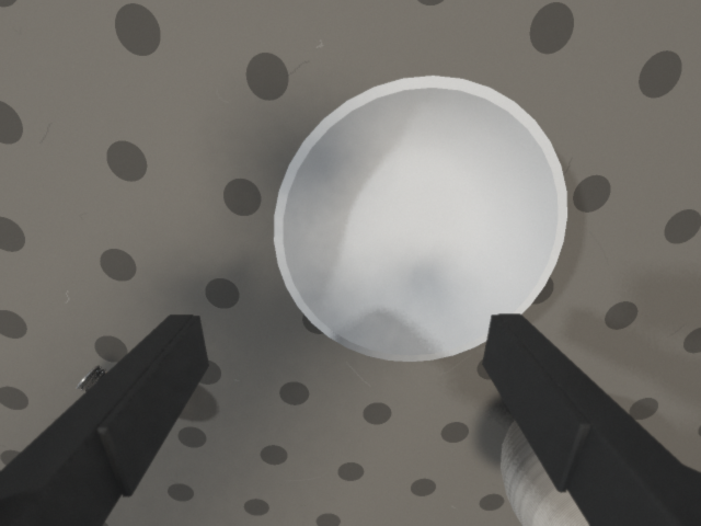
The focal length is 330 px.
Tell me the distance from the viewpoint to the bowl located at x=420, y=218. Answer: 0.131m
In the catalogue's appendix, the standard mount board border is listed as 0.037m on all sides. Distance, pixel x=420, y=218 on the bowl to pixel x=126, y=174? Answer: 0.117m
